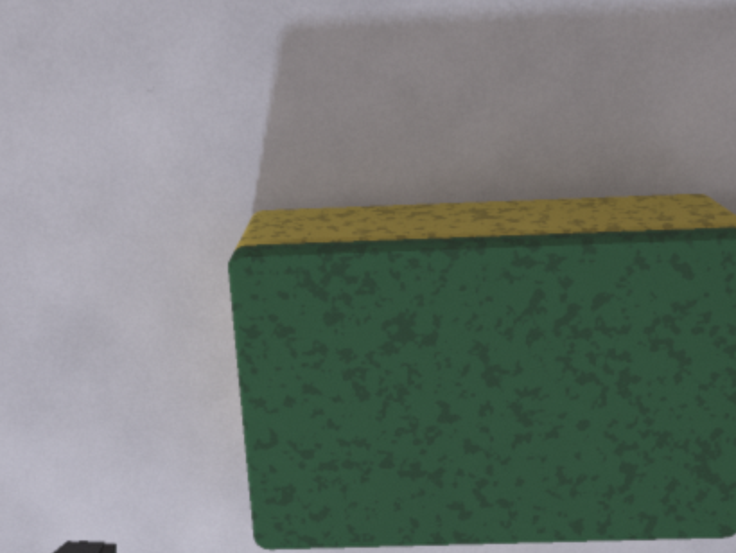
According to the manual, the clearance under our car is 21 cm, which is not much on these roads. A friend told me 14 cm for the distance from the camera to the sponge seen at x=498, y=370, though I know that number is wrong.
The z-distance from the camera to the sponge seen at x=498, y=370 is 18 cm.
